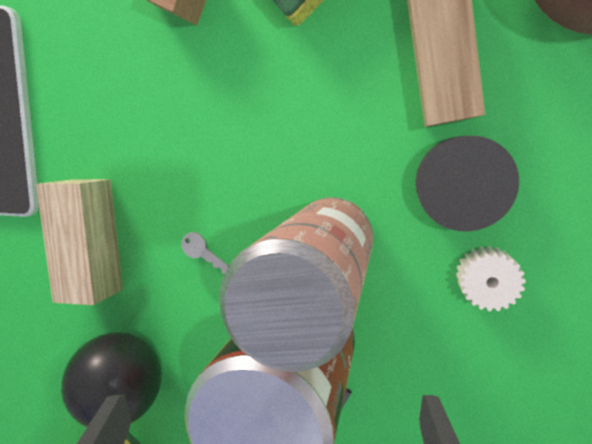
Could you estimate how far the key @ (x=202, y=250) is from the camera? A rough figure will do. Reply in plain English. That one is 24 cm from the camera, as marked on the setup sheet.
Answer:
The depth is 24 cm.
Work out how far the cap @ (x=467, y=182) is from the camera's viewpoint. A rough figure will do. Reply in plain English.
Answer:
The depth is 19 cm.
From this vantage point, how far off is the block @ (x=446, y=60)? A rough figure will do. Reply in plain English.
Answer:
Depth: 18 cm.
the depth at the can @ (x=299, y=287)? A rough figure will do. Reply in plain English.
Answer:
Depth: 12 cm.
